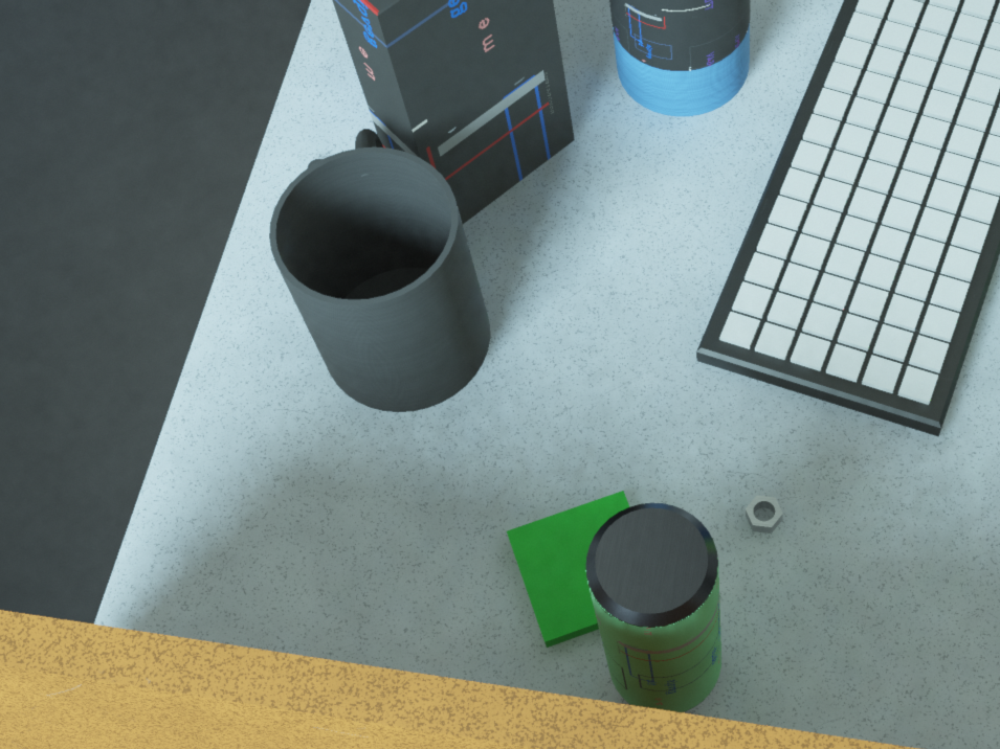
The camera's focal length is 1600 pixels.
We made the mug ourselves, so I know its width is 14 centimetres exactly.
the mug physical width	14 centimetres.
